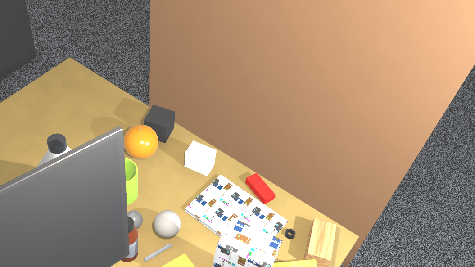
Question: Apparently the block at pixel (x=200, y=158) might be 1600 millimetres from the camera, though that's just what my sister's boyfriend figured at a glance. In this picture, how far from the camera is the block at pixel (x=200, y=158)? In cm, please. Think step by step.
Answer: Physical span ≈ 7.0 cm
Endpoints: (185, 151), (214, 164)
Span in pixels = √((214 − 185)² + (164 − 151)²) = 32 px
Focal length ≈ 520 px
Distance = focal length × physical span ÷ span in pixels = 520 × 7.0 ÷ 32 = 113.8 cm
